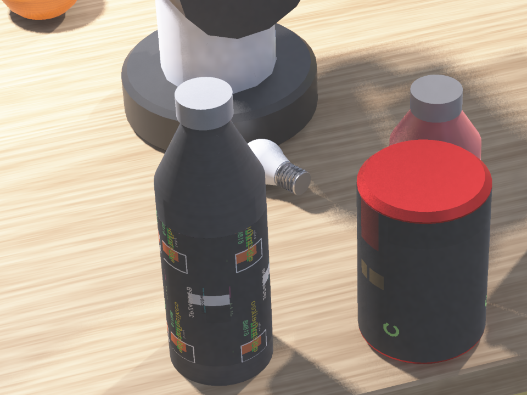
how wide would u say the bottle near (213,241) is approx. 5.9 centimetres
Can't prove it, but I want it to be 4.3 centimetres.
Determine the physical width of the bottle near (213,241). approx. 5.9 centimetres
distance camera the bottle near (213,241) approx. 96.2 centimetres
